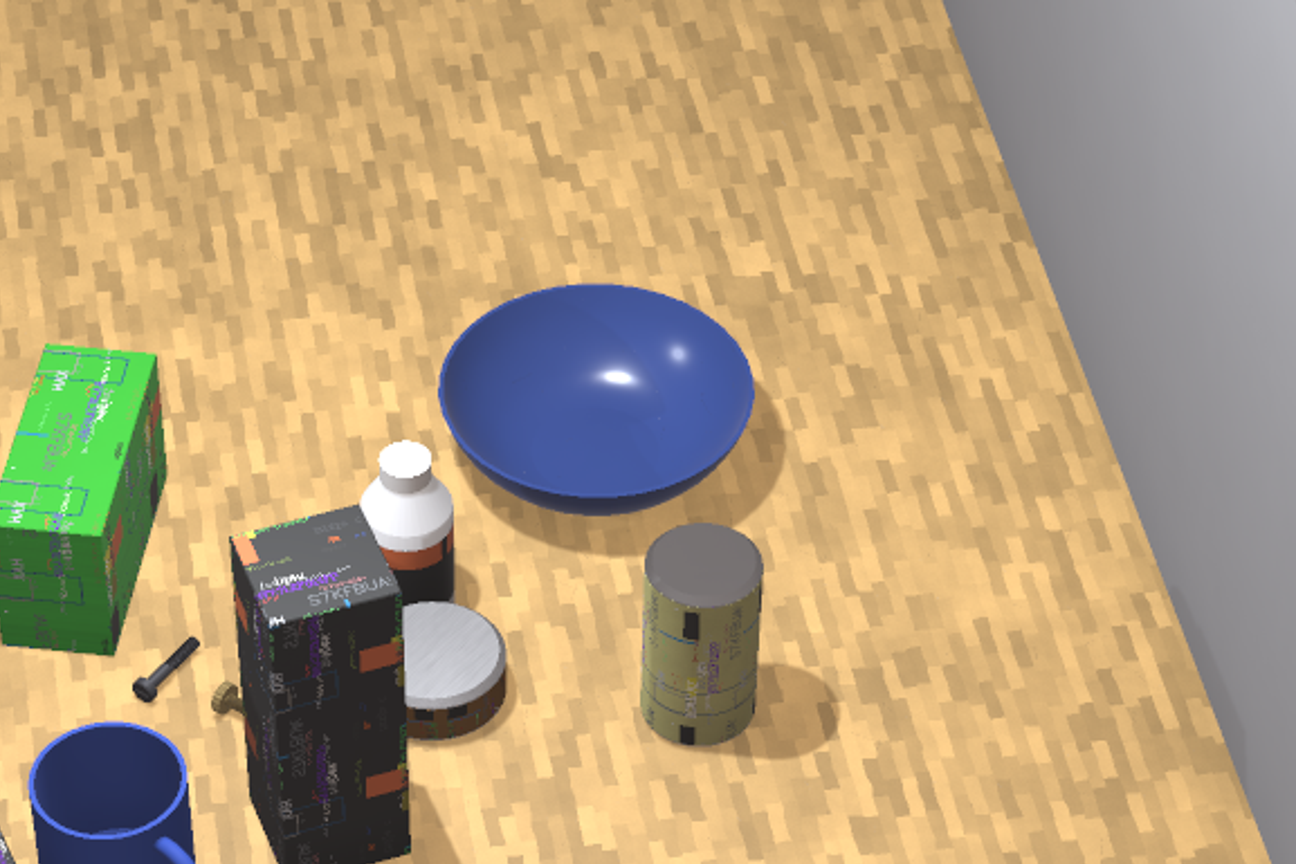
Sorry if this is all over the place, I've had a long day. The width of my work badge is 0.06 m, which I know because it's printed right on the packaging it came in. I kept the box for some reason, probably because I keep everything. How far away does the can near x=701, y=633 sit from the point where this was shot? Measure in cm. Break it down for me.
Real size ≈ 6.4 cm
Edges: (643, 631), (757, 638)
Size in pixels = √((757 − 643)² + (638 − 631)²) = 114 px
Focal length ≈ 4000 px
Distance from the camera = focal length × real size / size in pixels = 4000 × 6.4 / 114 = 224.6 cm
